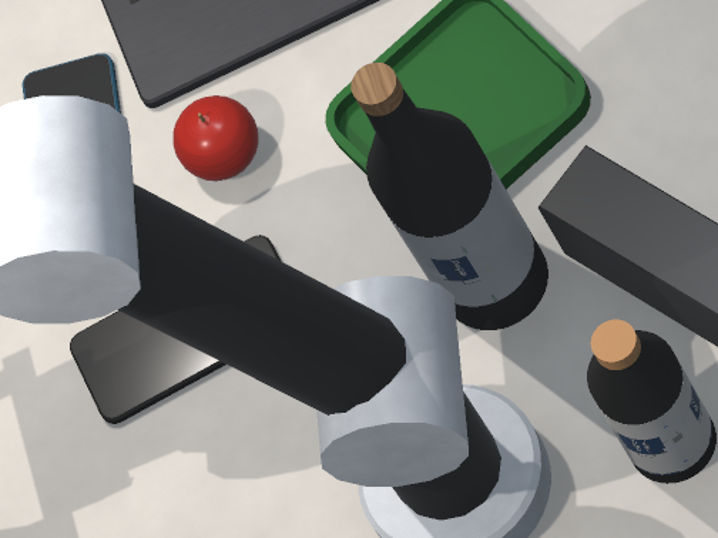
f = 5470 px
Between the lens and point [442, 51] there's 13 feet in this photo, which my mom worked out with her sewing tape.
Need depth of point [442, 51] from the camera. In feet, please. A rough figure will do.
13 feet, going by the figure you gave.
